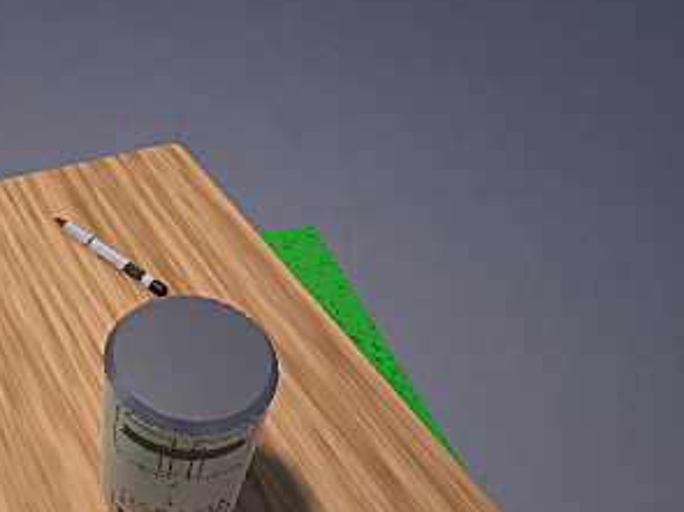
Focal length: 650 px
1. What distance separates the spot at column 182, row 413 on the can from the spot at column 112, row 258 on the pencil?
0.22 m
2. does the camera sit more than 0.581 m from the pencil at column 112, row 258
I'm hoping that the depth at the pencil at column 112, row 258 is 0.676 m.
no
